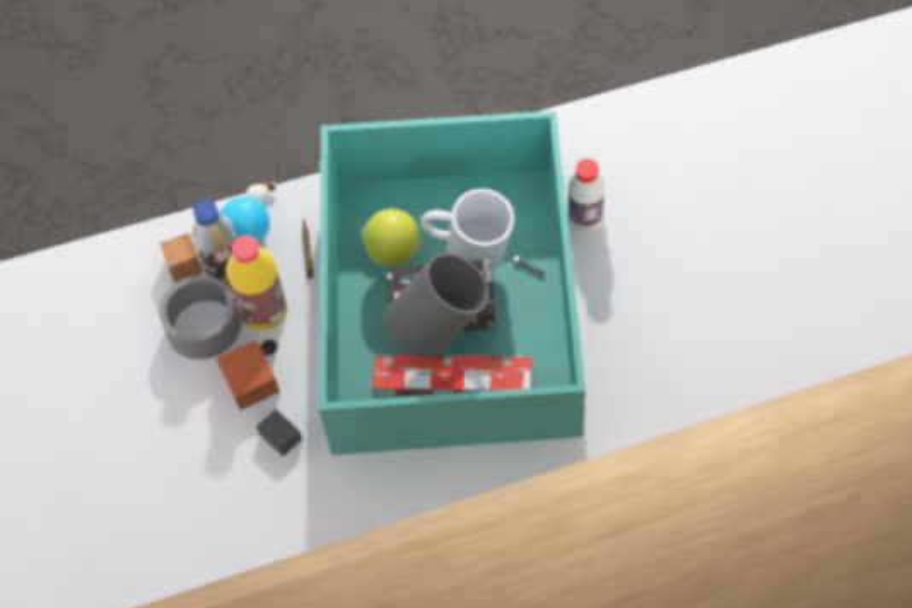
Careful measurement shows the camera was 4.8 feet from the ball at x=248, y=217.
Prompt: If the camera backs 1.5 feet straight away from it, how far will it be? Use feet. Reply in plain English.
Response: It works out to 6.3 feet.

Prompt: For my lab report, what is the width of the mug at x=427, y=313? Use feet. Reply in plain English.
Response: 0.2 feet wide.

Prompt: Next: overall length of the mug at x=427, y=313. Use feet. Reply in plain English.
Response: 0.3 feet.

